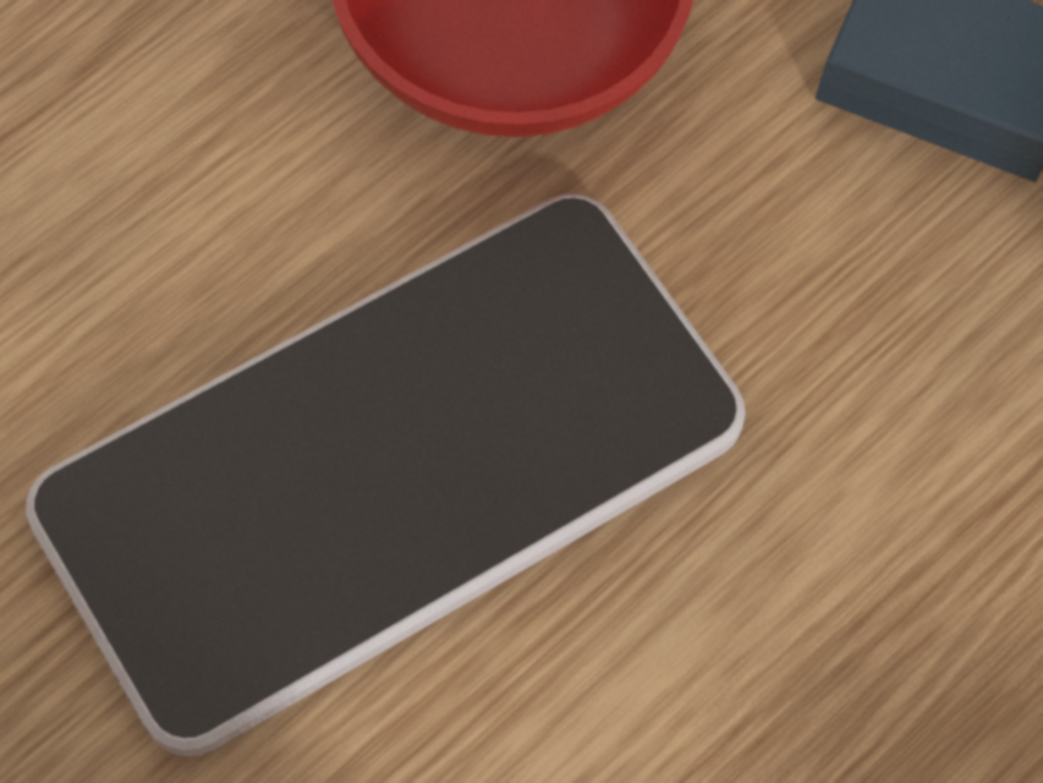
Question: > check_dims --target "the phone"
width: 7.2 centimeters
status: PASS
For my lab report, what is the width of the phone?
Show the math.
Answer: Actual size ≈ 7.2 cm (from the question)
There's nothing to calculate: the width is 7.2 cm.
